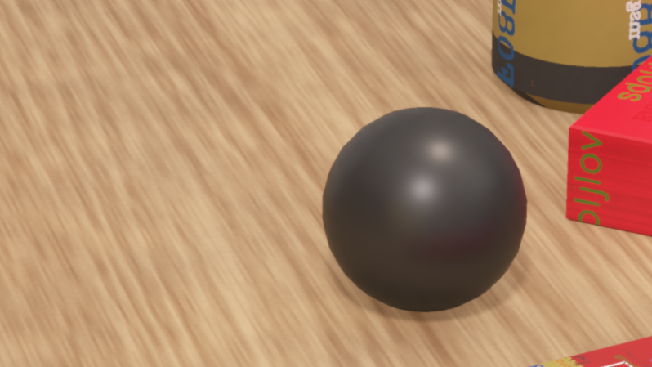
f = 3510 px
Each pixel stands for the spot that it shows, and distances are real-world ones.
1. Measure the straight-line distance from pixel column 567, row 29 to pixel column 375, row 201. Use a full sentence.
Between pixel column 567, row 29 and pixel column 375, row 201, the distance is 16.5 centimeters.
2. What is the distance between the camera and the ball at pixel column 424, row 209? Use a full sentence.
The camera sees the ball at pixel column 424, row 209 at a depth of 94.3 centimeters.
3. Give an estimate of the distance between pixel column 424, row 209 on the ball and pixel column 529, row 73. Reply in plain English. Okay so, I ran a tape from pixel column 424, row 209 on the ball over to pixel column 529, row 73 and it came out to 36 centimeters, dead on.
Straight-line distance, pixel column 424, row 209 on the ball to pixel column 529, row 73: 36 centimeters.
